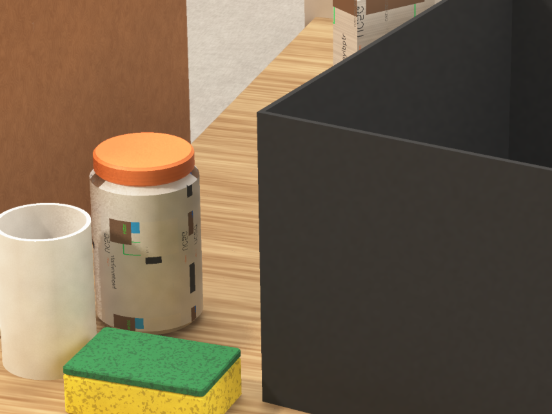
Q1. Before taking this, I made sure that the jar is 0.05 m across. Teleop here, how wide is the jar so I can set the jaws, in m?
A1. 0.05

